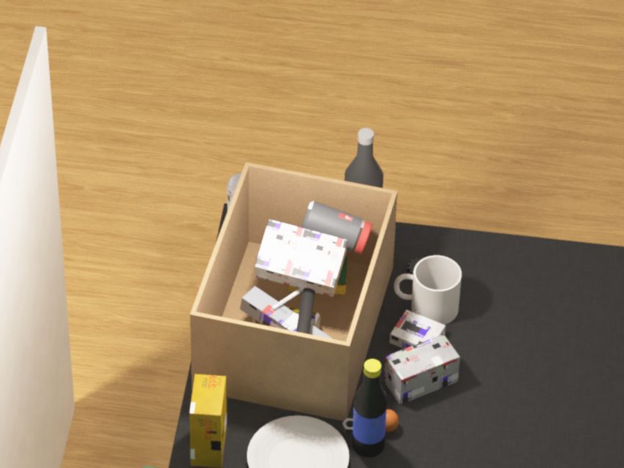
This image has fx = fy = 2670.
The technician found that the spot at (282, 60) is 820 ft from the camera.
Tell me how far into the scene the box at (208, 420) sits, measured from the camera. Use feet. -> 15.8 ft.
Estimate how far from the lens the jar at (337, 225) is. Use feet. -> 16.7 ft.
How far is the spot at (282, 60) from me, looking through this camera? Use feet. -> That 820 ft doesn't fit this picture. I'd estimate 22.1 ft.
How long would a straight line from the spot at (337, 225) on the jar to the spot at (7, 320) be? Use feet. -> 2.1 ft.
